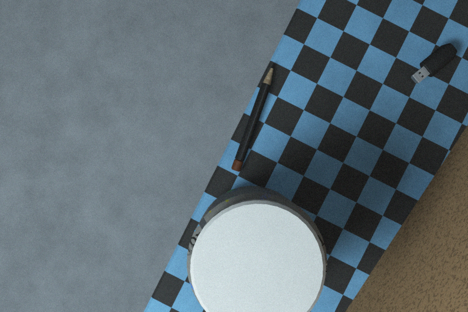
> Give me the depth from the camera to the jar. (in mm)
366 mm.
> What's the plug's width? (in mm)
14 mm.
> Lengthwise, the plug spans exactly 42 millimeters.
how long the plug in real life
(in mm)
42 mm.
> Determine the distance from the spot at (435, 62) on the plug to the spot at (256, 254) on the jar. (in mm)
232 mm.
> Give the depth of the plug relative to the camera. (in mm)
485 mm.
